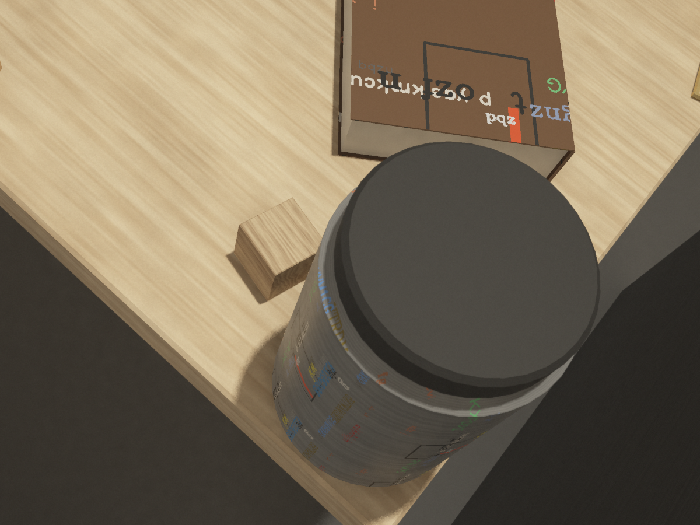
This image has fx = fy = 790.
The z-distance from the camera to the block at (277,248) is 34.9 centimetres.
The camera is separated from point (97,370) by 122.3 centimetres.
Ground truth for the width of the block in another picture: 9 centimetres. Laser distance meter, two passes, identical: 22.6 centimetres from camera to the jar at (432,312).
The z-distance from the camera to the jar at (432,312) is 22.6 centimetres.
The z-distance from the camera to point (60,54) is 40.3 centimetres.
